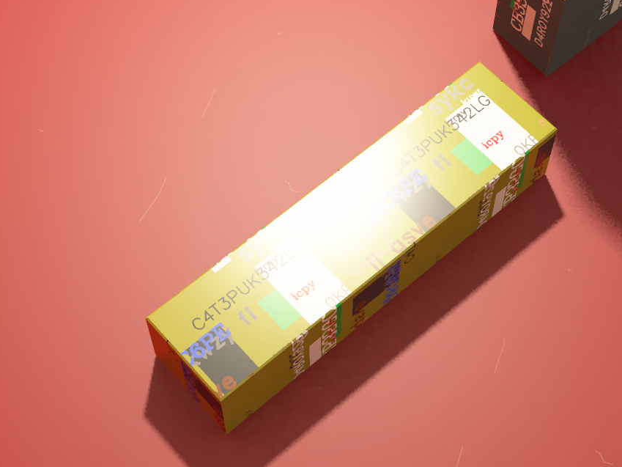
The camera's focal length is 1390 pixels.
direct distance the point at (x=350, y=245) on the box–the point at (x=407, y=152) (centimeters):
5.1
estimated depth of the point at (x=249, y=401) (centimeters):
56.9
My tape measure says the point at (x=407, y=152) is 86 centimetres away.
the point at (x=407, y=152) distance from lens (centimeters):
86
